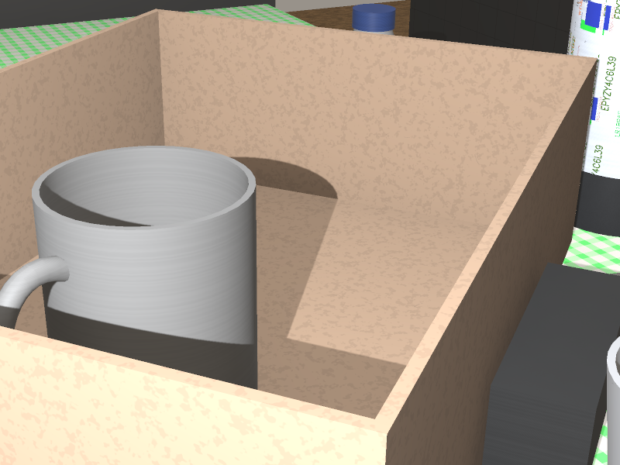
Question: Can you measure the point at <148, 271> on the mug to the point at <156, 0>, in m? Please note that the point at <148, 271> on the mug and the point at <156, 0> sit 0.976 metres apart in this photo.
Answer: 0.976 metres

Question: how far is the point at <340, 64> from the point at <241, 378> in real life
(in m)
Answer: 0.317 metres

